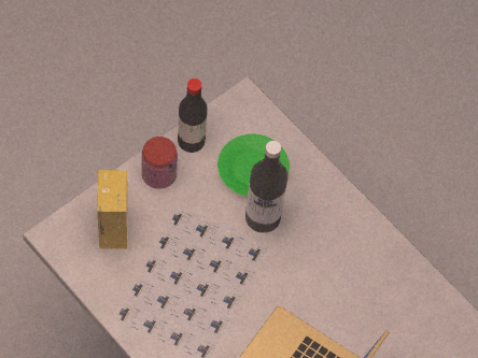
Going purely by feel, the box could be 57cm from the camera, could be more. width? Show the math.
Depth ≈ 311.5 cm
Opposite edges: (97, 209), (127, 209)
Apparent size = 127 - 97 = 30 px
Focal length ≈ 1560 px
Physical size = depth * apparent size / focal length = 311.5 * 30 / 1560 = 6.0 cm
